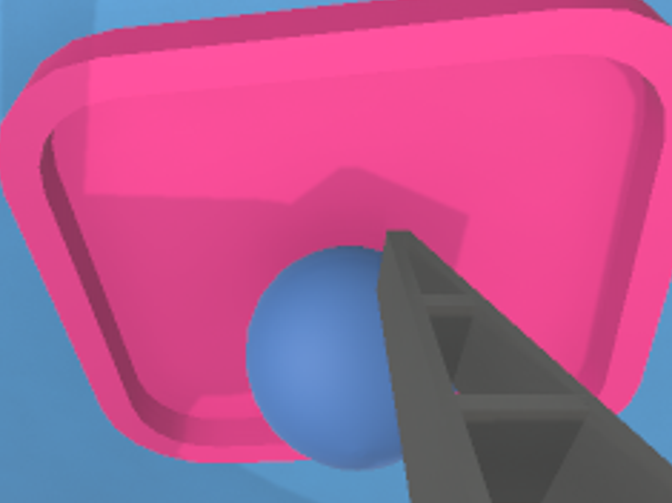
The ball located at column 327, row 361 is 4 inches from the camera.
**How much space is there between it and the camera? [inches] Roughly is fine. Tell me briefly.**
Depth: 4 inches.

